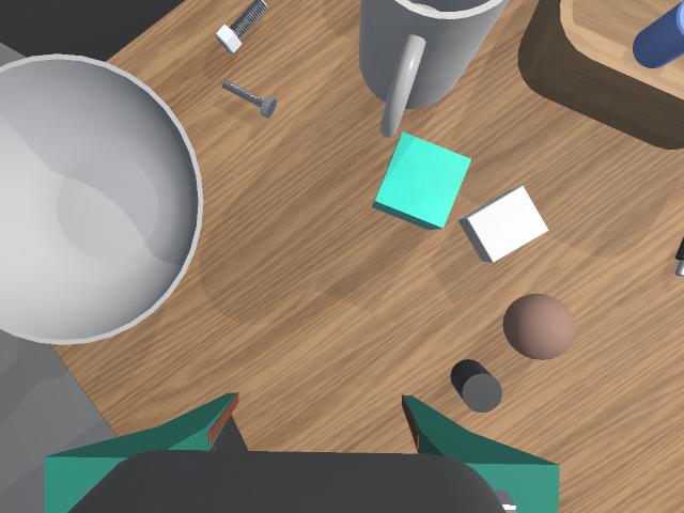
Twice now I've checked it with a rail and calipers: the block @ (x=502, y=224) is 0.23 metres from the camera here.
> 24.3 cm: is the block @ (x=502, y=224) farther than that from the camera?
No
